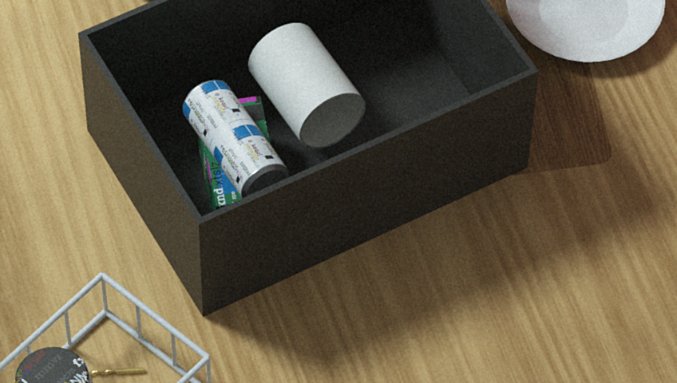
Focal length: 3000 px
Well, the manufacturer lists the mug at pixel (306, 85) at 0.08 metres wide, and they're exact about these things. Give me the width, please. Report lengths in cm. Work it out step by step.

Actual span ≈ 8.0 cm, as given
Answer: 8.0 cm
